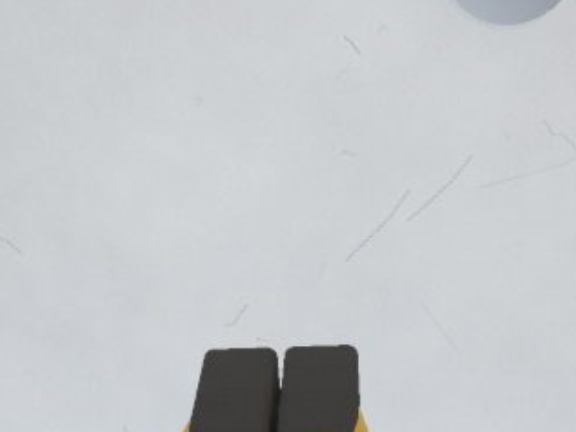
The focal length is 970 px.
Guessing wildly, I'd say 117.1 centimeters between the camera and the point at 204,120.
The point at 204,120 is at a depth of 20.2 centimeters.
